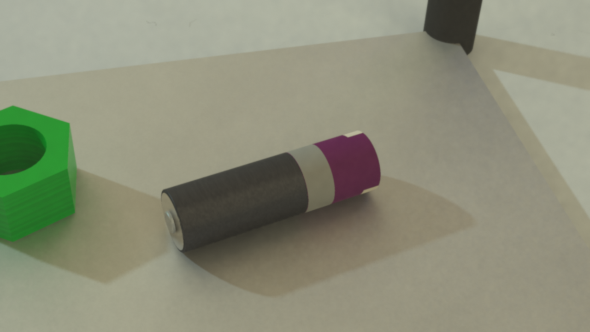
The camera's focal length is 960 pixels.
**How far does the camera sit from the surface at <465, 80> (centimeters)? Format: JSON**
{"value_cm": 37.8}

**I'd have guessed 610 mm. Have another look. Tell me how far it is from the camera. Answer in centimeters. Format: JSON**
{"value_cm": 37.8}

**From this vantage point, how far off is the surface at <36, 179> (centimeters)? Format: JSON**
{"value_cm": 29.9}

